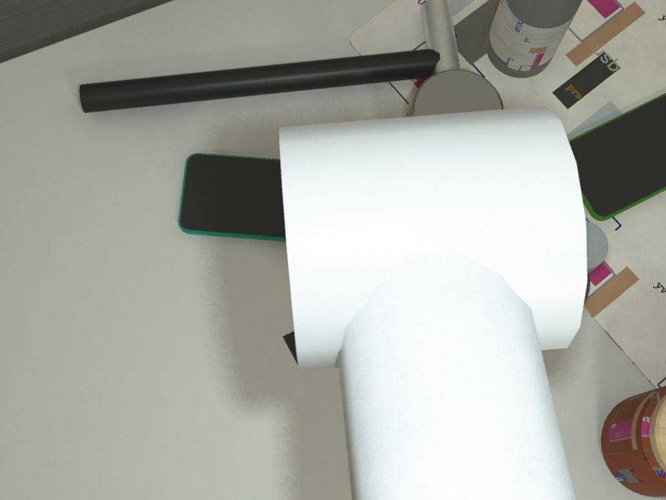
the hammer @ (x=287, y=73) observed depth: 80 cm.
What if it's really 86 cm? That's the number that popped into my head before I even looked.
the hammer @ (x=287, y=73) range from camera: 80 cm.
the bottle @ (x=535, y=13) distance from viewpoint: 72.4 cm.
